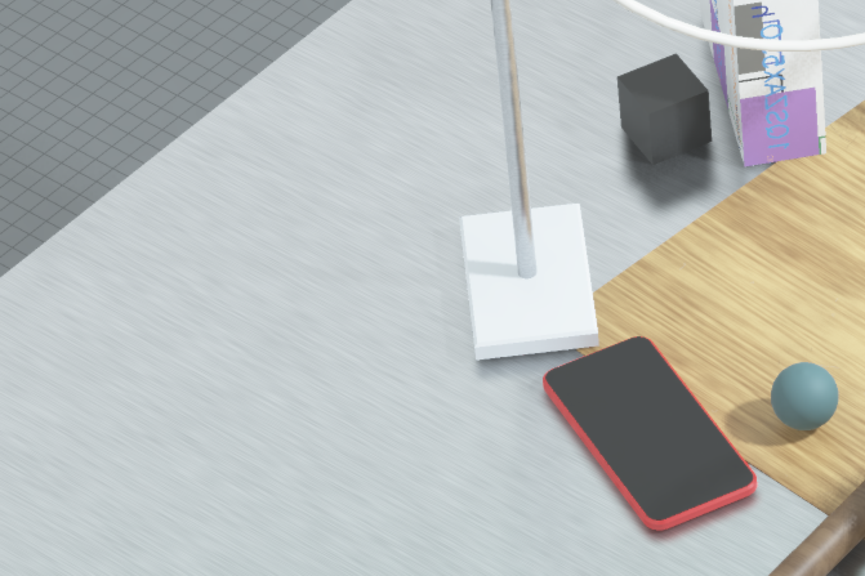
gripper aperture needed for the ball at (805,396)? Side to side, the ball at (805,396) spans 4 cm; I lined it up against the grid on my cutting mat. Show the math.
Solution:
True size ~ 4.0 cm (as stated)
No estimate is needed, so the answer is 4.0 cm.
